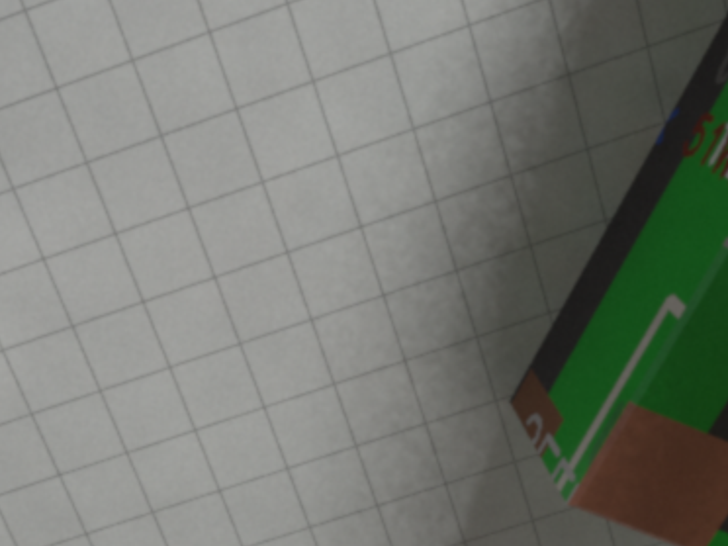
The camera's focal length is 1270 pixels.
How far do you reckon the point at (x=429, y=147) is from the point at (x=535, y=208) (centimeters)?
Around 1.9 cm, point to point.
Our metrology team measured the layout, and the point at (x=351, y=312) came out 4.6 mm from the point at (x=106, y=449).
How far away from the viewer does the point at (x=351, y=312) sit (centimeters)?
The point at (x=351, y=312) sits about 20 cm away.
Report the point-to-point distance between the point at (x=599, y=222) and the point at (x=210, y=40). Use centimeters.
It's about 6.6 cm.
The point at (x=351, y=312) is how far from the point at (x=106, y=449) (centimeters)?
It looks closer to 4.6 cm, so I'd double-check that 4.6 mm.
